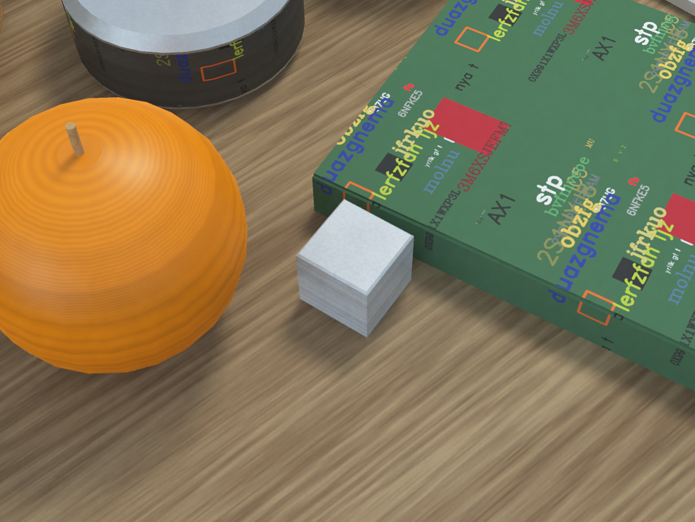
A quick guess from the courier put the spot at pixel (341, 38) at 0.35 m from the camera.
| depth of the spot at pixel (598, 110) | 0.339 m |
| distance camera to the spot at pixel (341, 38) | 0.385 m |
